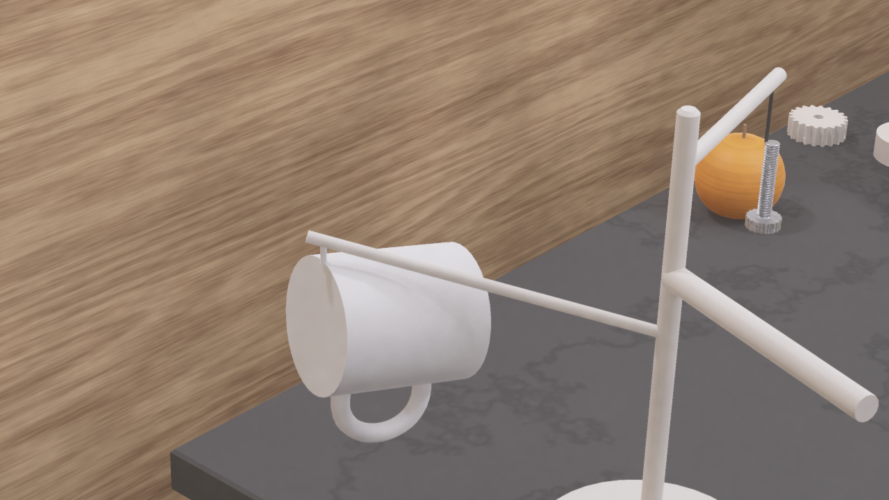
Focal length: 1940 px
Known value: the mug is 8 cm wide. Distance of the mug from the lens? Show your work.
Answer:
Actual size: about 8.0 cm (from the question)
Opposite edges: (287, 329), (466, 378)
Apparent size = sqrt((466 - 287)^2 + (378 - 329)^2) = 186 px
Depth = focal length * actual size / apparent size = 1940 * 8.0 / 186 = 83.4 cm
